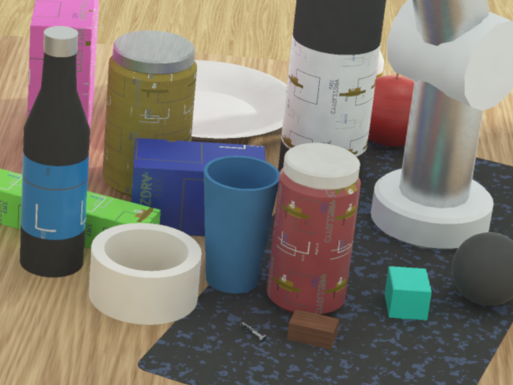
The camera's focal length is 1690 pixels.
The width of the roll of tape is 0.3 ft.
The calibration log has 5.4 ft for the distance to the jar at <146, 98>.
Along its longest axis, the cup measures 0.4 ft.
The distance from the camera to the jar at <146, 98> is 5.4 ft.
